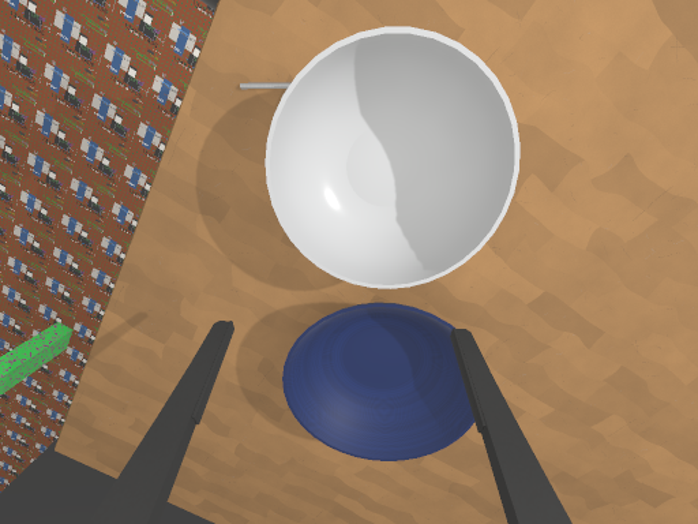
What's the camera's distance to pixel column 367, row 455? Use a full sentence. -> In camera coordinates, pixel column 367, row 455 has a depth of 0.321m.
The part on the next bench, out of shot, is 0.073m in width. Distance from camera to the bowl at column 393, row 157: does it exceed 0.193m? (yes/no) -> yes
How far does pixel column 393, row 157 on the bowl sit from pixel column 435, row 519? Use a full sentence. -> Going straight from pixel column 393, row 157 on the bowl to pixel column 435, row 519 covers 0.465m.
